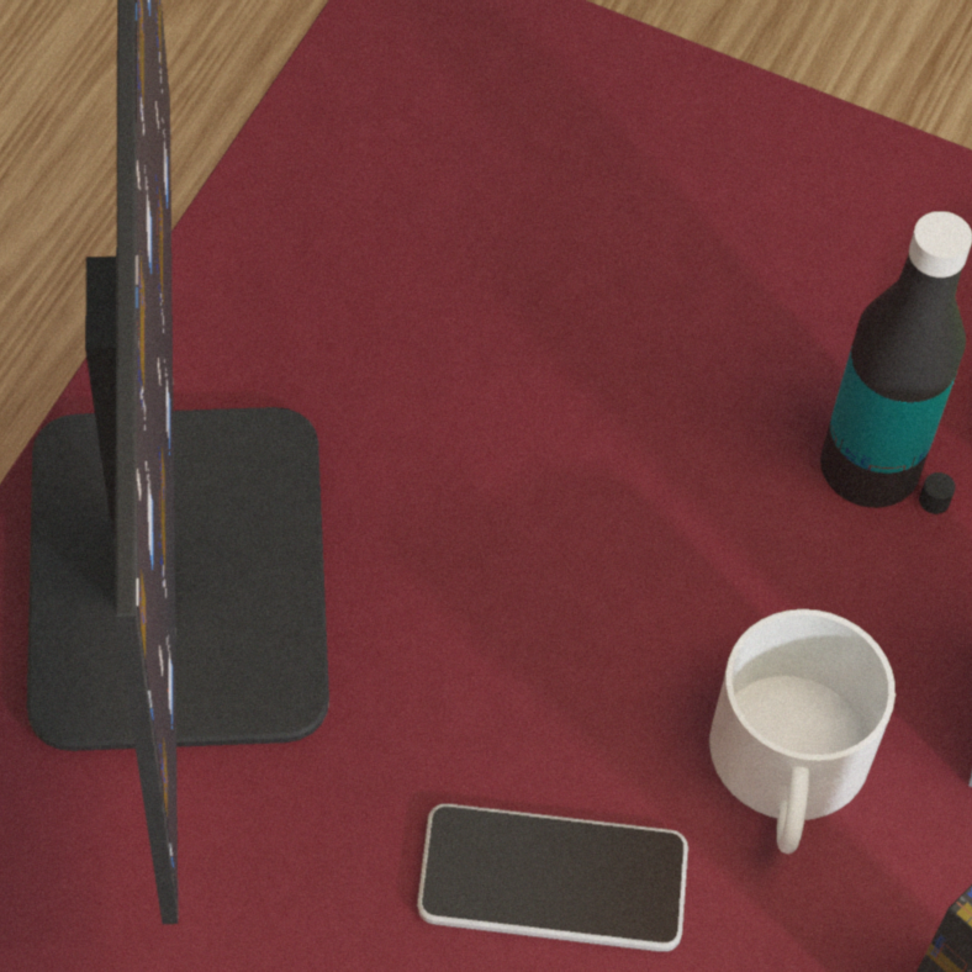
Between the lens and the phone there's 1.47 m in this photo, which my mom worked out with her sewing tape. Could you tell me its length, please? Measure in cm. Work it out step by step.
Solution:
Distance from the camera ≈ 147.0 cm (your figure)
Edge pixels: (424, 862), (683, 892)
Apparent span = √((683 - 424)² + (892 - 862)²) = 261 px
Focal length ≈ 2710 px
Actual span = distance from the camera × apparent span / focal length = 147.0 × 261 / 2710 = 14.2 cm
